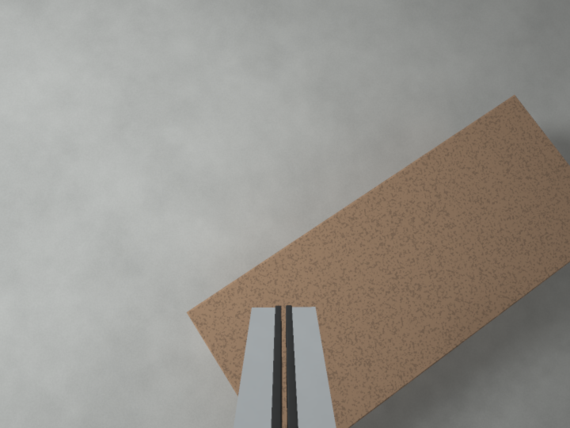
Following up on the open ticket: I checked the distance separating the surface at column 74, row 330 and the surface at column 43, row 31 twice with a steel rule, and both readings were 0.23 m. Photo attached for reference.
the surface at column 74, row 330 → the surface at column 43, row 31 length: 0.23 m
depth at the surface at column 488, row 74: 0.289 m
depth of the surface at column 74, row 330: 0.247 m
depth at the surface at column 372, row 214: 0.198 m
